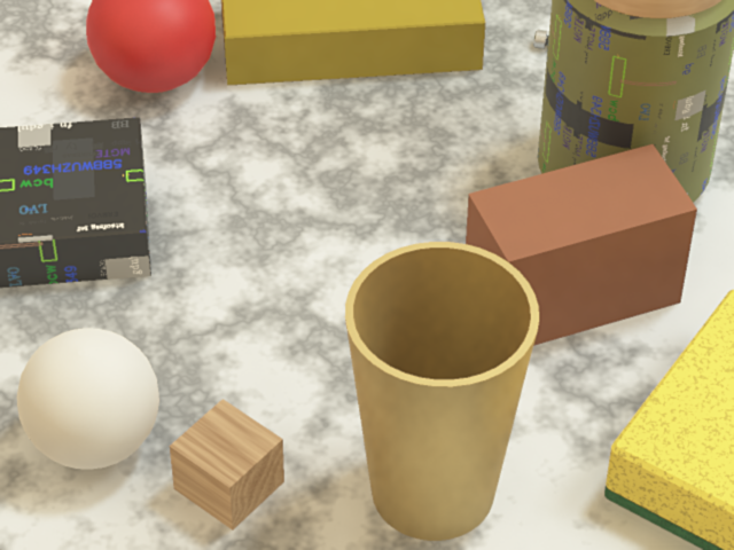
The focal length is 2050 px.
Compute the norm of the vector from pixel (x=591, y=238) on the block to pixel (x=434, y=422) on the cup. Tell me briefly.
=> Close to 139 mm.
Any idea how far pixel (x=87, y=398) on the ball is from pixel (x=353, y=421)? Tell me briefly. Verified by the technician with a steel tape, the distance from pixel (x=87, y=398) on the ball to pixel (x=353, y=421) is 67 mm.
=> I get 67 mm.
